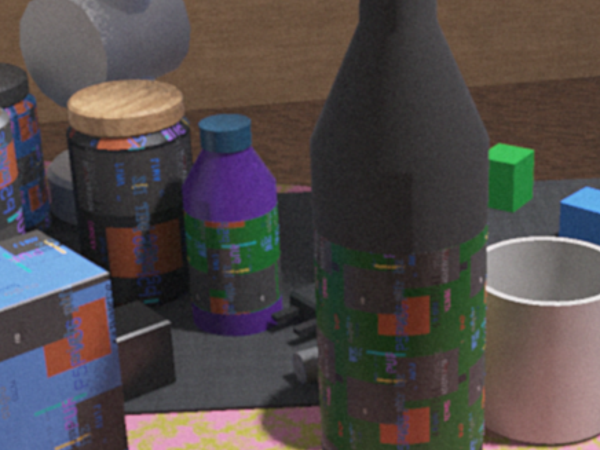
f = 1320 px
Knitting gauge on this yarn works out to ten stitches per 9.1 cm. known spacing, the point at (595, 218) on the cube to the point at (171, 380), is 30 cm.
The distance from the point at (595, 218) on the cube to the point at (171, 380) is 30 cm.
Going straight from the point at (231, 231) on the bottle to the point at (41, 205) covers 21.2 cm.
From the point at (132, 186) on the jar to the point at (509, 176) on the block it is 28.1 cm.
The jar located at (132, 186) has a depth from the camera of 77.9 cm.
